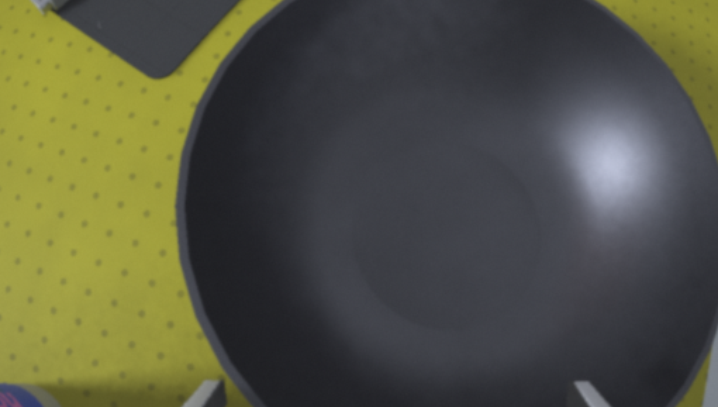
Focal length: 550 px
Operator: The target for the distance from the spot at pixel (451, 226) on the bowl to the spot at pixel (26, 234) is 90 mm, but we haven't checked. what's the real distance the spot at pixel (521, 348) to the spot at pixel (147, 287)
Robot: Approximately 153 mm.
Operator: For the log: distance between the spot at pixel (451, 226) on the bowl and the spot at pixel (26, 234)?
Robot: 187 mm or so.
